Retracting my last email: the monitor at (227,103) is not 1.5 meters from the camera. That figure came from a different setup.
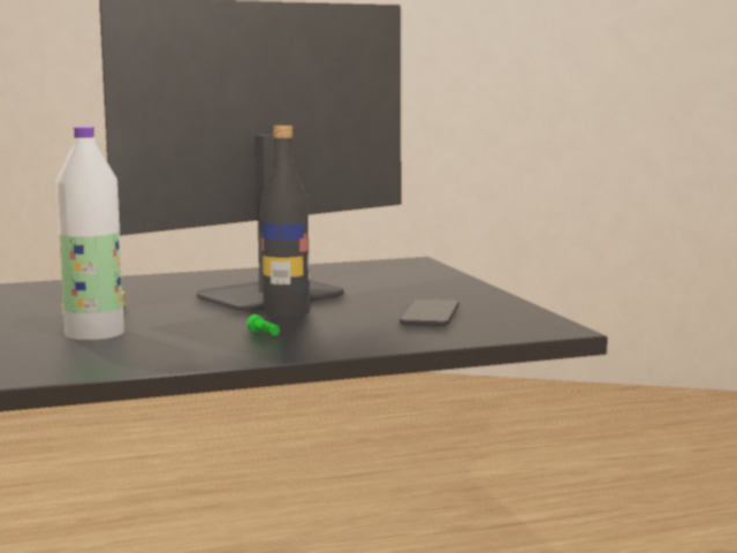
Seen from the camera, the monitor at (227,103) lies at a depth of 1.95 meters.
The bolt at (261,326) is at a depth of 1.77 meters.
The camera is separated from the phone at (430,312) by 1.88 meters.
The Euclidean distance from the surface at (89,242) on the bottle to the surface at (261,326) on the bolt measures 0.28 meters.
